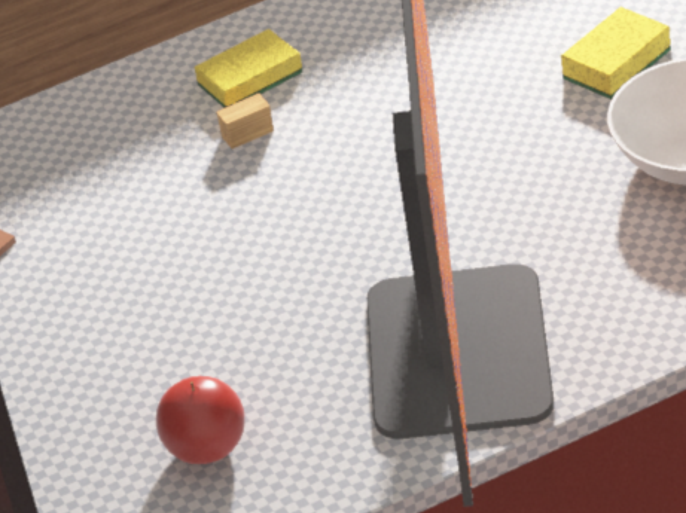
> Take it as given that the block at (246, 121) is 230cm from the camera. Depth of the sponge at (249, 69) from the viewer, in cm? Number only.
236
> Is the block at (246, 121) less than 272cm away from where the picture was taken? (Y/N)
Y
